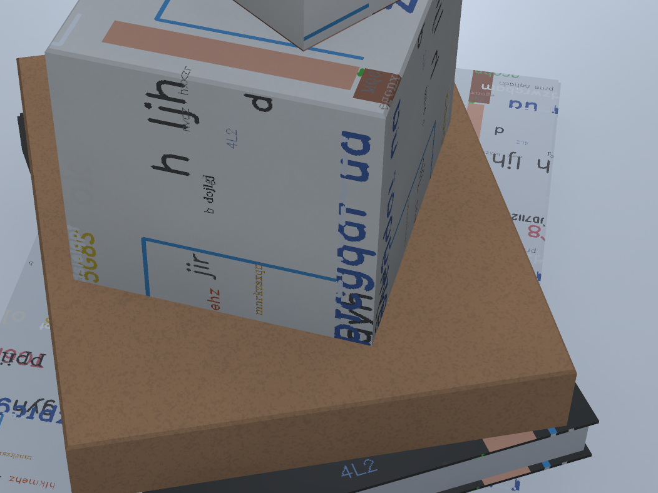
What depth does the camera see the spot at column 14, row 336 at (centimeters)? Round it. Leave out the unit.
47
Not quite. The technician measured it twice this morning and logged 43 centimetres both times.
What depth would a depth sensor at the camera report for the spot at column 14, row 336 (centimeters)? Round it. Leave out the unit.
43
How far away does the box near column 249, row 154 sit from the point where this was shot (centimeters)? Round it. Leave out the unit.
35
